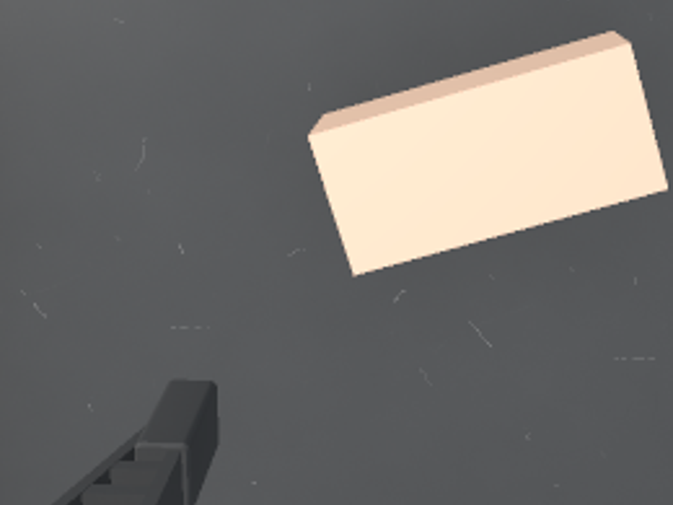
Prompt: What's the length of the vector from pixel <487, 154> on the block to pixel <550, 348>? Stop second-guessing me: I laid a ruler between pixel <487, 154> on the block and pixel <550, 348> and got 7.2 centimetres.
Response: Between pixel <487, 154> on the block and pixel <550, 348>, the distance is 7.2 centimetres.

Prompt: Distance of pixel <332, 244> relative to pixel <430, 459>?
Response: A string stretched from pixel <430, 459> to pixel <332, 244> would measure 7.2 centimetres.

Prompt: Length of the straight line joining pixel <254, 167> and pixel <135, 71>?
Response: The segment joining pixel <254, 167> and pixel <135, 71> has a length of 4.2 centimetres.

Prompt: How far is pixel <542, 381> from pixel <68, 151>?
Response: A string stretched from pixel <542, 381> to pixel <68, 151> would measure 14.9 centimetres.

